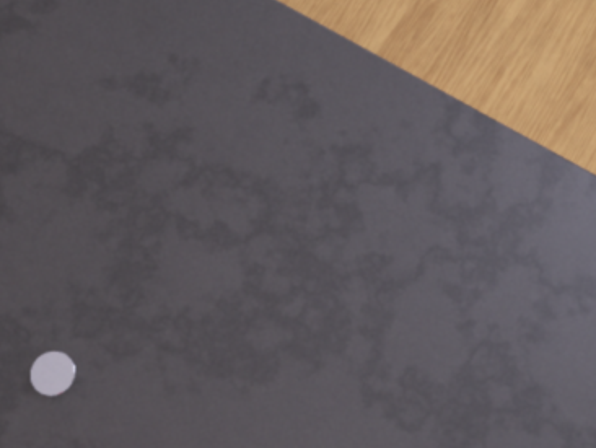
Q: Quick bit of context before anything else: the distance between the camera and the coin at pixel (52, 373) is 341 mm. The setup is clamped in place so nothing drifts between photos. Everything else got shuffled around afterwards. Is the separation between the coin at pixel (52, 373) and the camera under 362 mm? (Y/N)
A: Y
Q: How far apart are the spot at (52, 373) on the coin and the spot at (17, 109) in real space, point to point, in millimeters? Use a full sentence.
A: The segment joining the spot at (52, 373) on the coin and the spot at (17, 109) has a length of 116 mm.
